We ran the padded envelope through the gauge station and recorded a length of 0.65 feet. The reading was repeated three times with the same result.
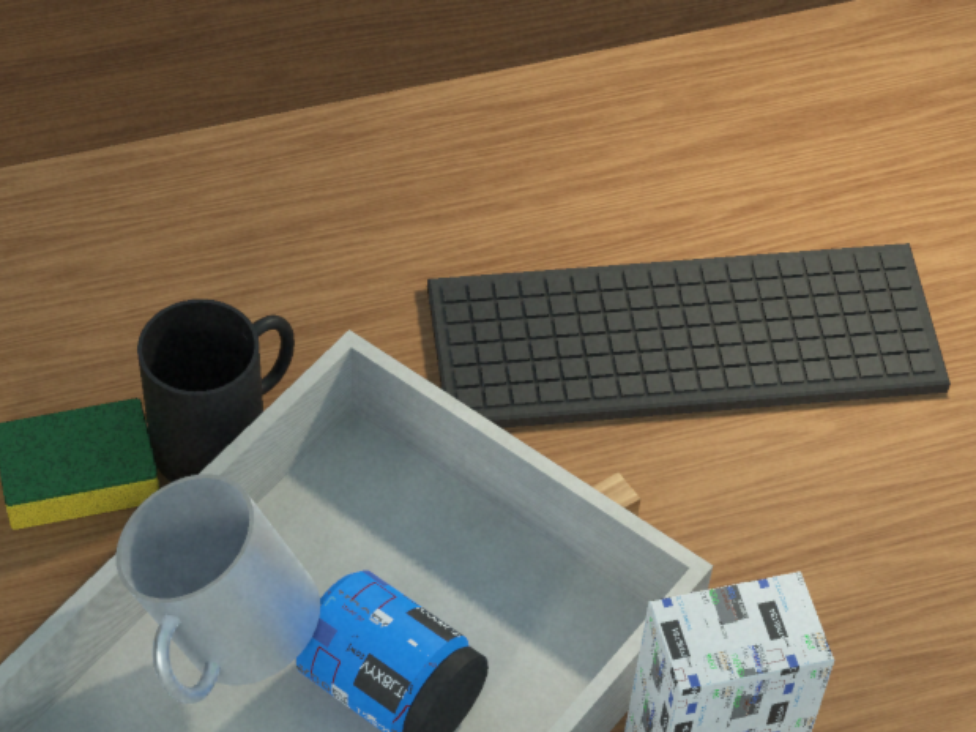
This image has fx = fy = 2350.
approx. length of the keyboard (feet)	1.2
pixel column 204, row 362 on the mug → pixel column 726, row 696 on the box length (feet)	1.5
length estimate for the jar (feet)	0.4
